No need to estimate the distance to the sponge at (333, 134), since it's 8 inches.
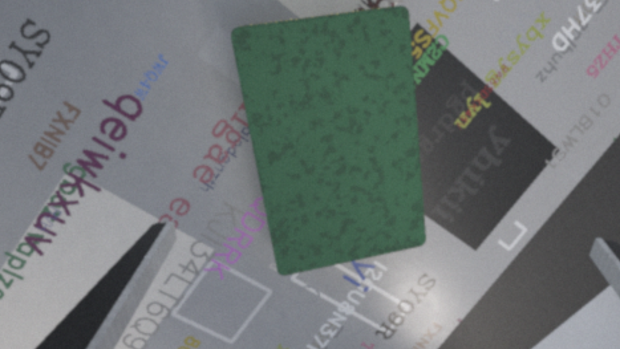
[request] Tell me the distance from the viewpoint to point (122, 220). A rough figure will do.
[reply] about 9 inches
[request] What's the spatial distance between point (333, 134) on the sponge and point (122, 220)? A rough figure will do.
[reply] about 4 inches
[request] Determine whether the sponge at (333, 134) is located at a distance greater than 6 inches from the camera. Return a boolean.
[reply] true
